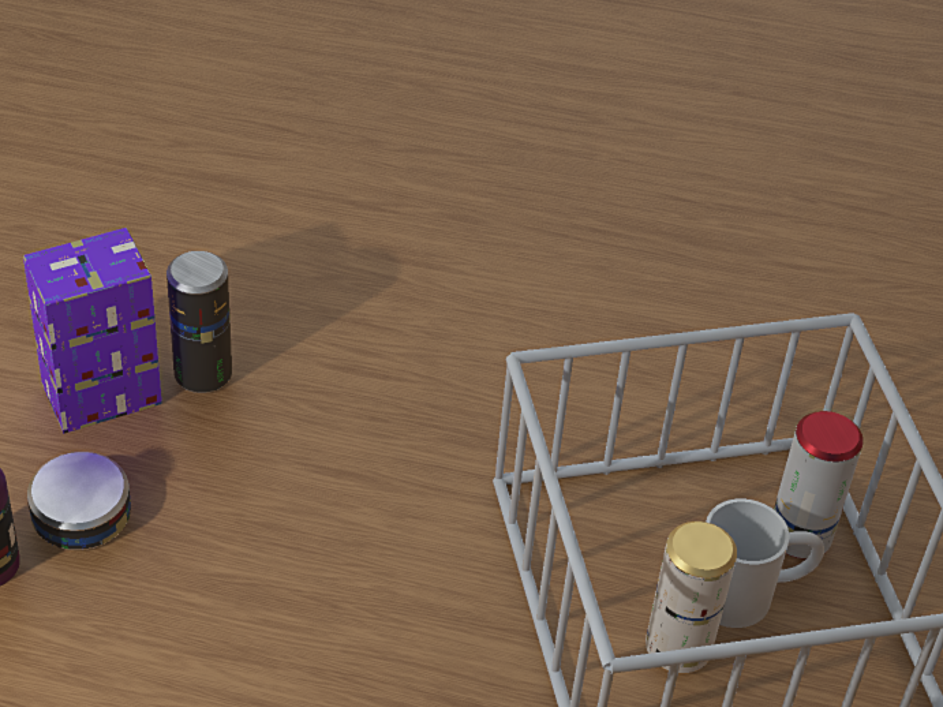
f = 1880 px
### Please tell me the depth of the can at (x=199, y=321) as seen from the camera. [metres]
1.63

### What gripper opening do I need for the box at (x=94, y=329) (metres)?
0.1

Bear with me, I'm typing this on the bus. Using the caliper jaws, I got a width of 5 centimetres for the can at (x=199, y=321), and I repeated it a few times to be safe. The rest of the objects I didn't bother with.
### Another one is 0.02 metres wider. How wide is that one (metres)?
0.07

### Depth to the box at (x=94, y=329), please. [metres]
1.56

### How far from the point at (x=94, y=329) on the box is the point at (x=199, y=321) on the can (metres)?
0.09

